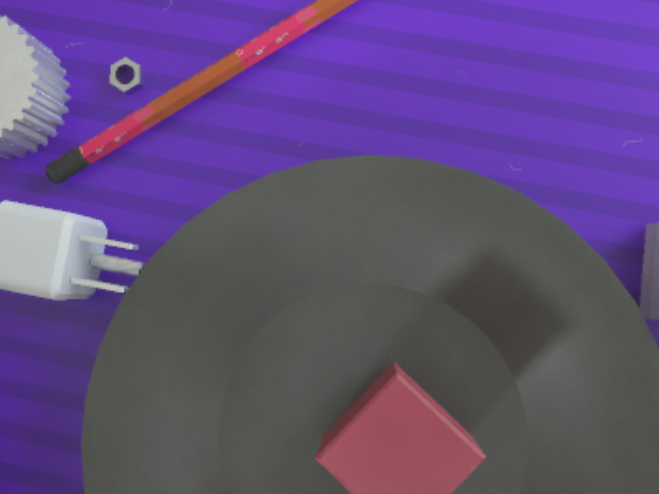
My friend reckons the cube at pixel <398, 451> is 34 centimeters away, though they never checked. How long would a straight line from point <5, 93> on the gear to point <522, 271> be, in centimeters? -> 16
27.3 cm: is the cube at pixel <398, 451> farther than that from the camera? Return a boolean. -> False
